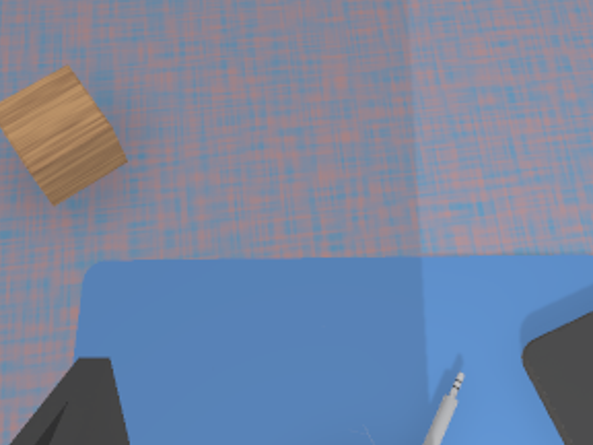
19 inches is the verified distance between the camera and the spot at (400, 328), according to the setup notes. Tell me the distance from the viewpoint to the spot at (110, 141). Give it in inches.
19.4 inches
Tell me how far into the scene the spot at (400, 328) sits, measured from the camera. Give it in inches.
19 inches
